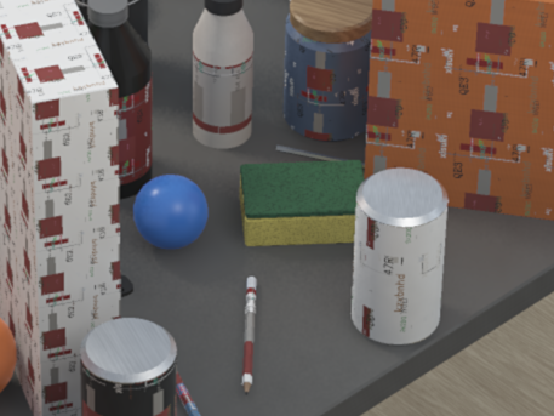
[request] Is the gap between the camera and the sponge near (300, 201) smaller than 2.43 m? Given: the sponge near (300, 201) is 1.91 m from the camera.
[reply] yep
